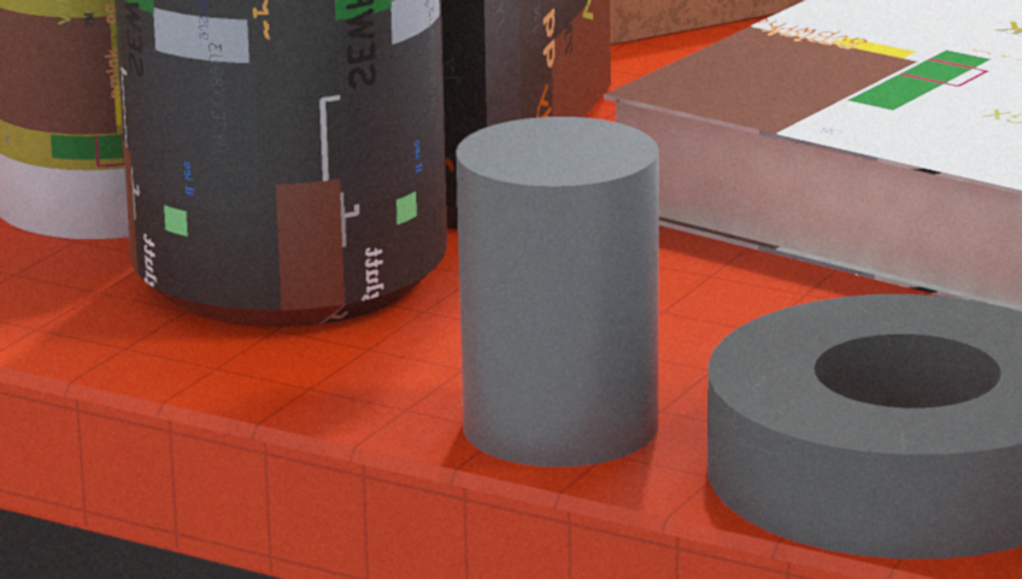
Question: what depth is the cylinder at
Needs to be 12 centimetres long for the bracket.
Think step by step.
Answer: Real size ≈ 6.2 cm
Opposite edges: (558, 117), (558, 466)
Apparent size = 466 − 117 = 349 px
Focal length ≈ 3490 px
Distance from the camera = focal length × real size / apparent size = 3490 × 6.2 / 349 = 62.0 cm
